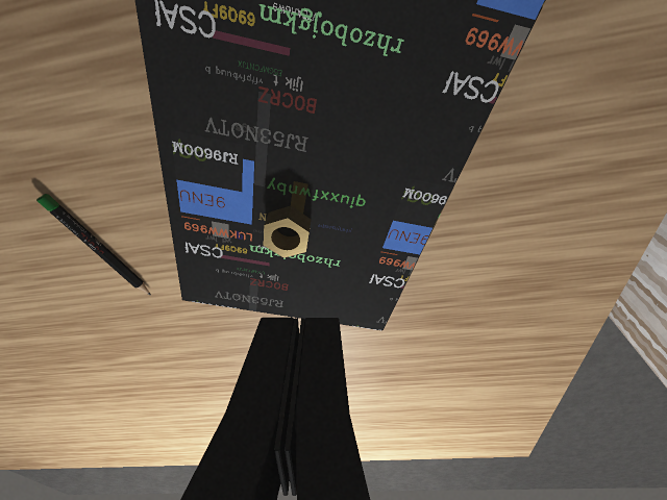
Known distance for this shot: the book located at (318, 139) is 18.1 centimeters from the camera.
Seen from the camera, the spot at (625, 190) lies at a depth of 23.8 centimeters.
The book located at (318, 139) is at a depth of 18.1 centimeters.
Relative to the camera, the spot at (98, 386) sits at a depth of 46.1 centimeters.
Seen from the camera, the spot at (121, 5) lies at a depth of 17.7 centimeters.
